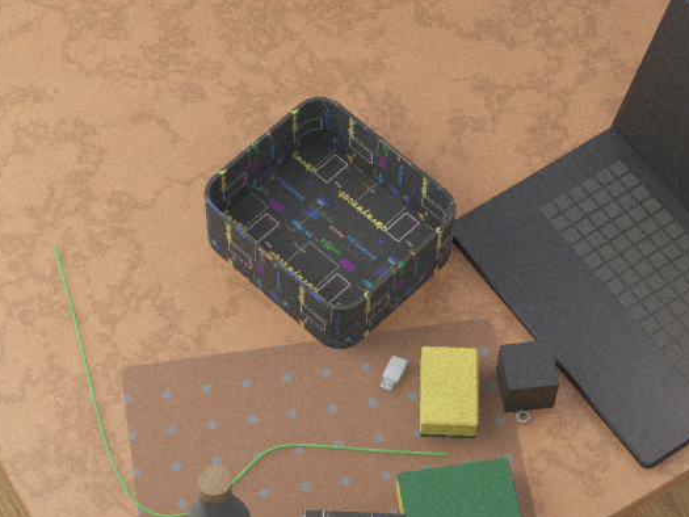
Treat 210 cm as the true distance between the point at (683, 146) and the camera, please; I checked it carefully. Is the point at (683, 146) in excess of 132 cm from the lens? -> Yes.
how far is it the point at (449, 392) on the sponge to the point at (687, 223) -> 33 cm.
